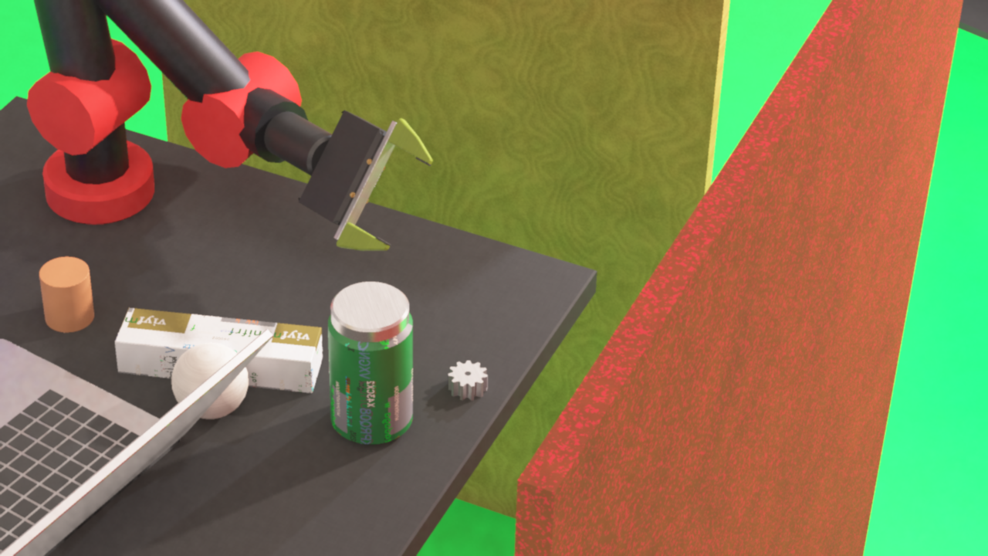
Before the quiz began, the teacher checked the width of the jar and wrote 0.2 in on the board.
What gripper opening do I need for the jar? It looks closer to 0.2 ft, so I'd double-check that 0.2 in.
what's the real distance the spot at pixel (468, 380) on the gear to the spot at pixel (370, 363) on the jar 0.5 ft
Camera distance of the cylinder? 6.7 ft
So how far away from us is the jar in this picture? 6.2 ft
